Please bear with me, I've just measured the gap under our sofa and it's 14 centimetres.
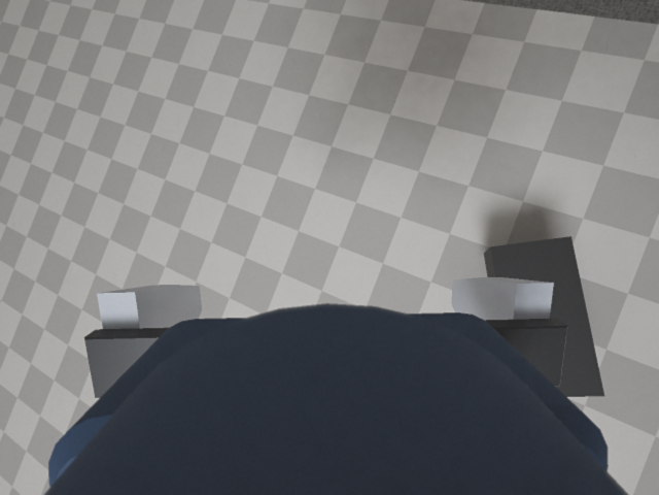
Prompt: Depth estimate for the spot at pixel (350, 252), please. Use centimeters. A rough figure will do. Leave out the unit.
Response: 31

